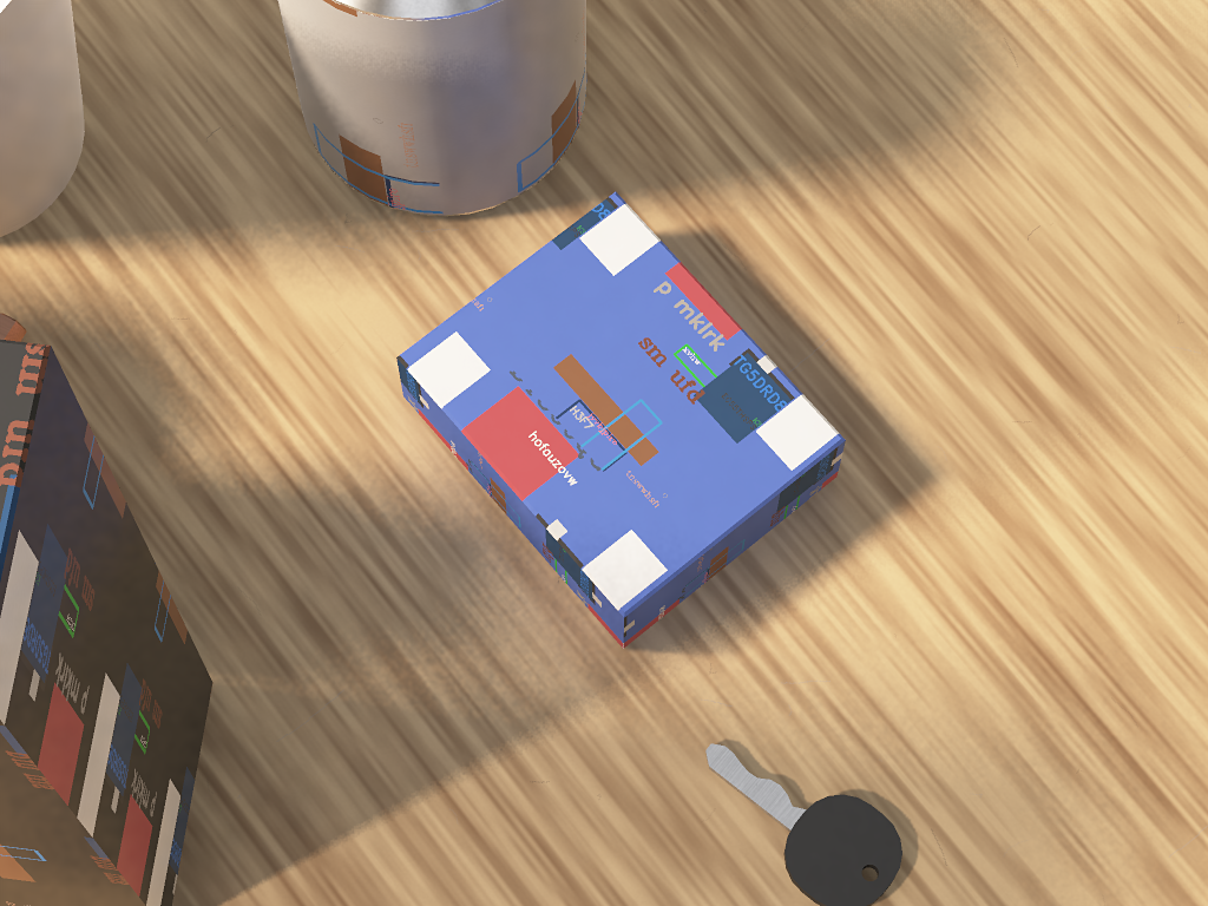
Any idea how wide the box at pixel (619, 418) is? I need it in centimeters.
9 centimeters
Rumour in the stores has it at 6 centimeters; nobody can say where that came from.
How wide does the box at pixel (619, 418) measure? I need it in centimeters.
9 centimeters
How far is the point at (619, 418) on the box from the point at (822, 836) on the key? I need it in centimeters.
11 centimeters
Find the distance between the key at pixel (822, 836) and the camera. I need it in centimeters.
65 centimeters
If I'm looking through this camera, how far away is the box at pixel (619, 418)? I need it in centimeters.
66 centimeters
